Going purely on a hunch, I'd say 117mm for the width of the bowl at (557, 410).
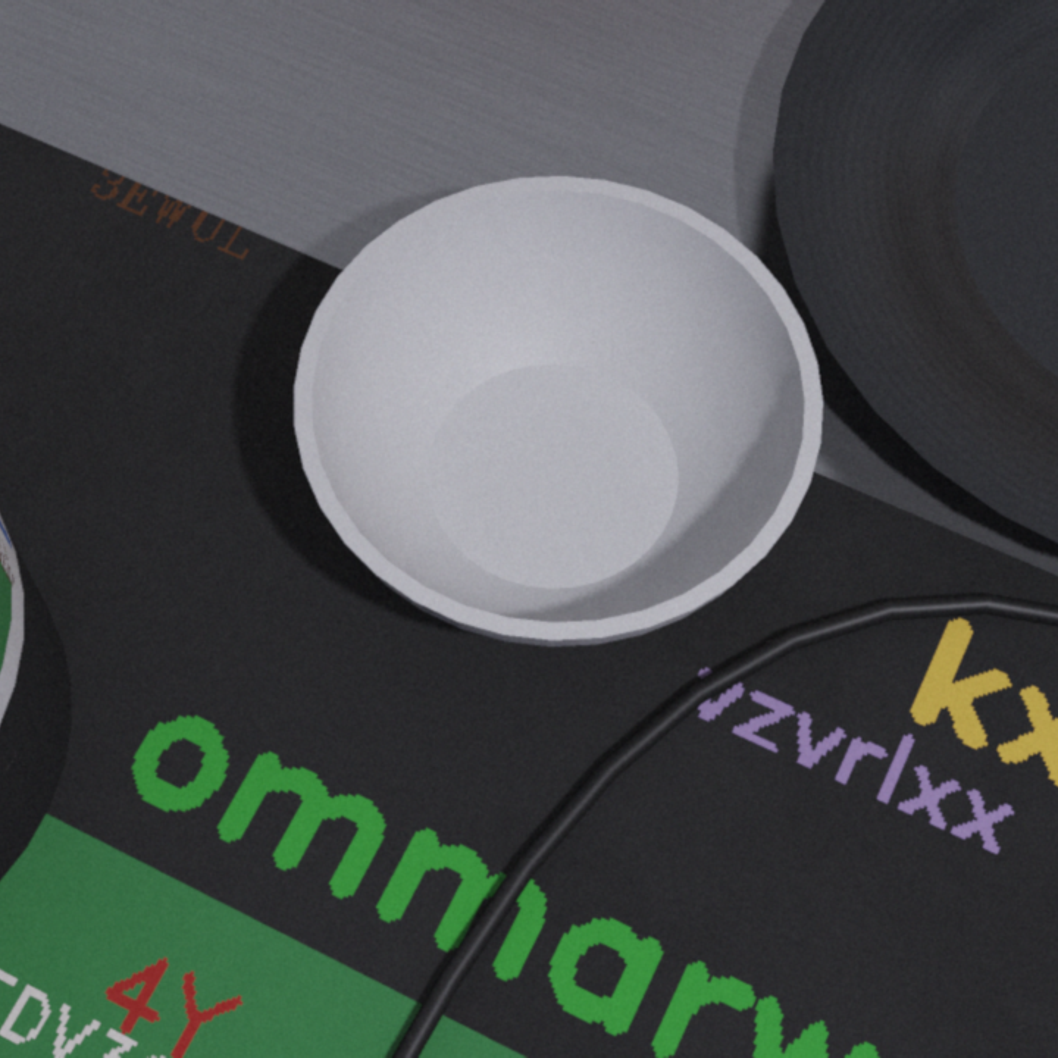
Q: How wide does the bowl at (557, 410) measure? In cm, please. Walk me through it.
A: Distance from the camera ~ 33.3 cm
Edge pixels: (383, 233), (733, 583)
Size in pixels = sqrt((733 - 383)**2 + (583 - 233)**2) = 495 px
Focal length ~ 1970 px
Physical size = distance from the camera * size in pixels / focal length = 33.3 * 495 / 1970 = 8.4 cm
